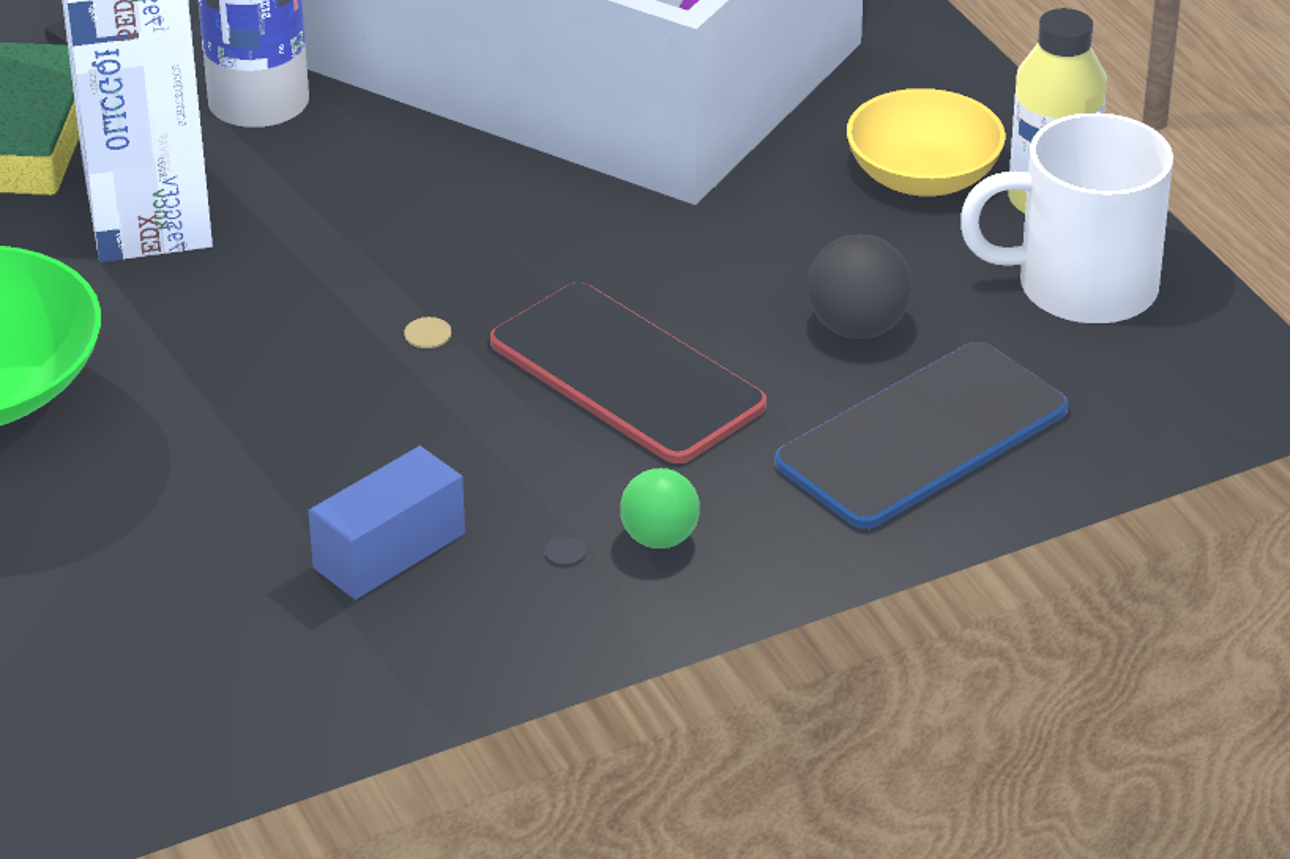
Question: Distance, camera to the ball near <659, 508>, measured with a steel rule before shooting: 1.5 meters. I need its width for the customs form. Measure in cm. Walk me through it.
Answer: Distance from the camera = 150.0 cm (from the question)
Opposite edges: (631, 536), (687, 480)
Span in the image = sqrt((687 - 631)^2 + (536 - 480)^2) = 79 px
Focal length: about 3320 px
Physical span = distance from the camera * span in the image / focal length = 150.0 * 79 / 3320 = 3.6 cm
